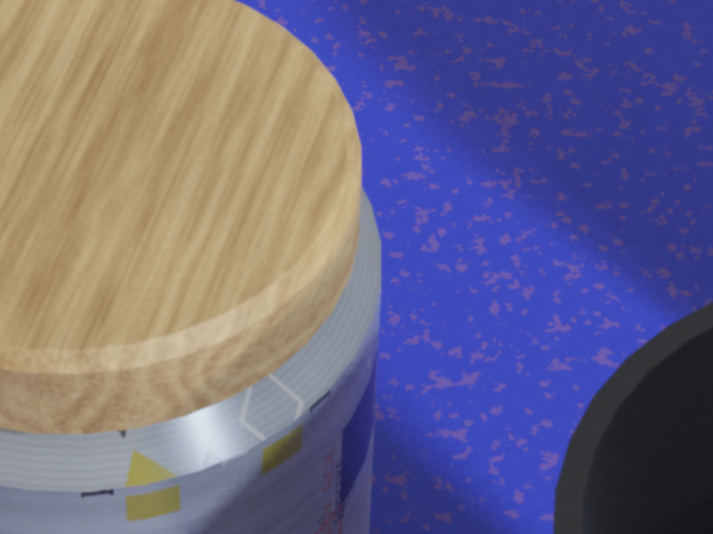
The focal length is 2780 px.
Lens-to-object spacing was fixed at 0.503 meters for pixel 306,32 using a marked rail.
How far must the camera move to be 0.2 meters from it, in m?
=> 0.303 meters
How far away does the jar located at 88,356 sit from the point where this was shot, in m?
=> ~0.323 meters
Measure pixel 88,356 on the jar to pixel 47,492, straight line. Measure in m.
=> ~0.021 meters
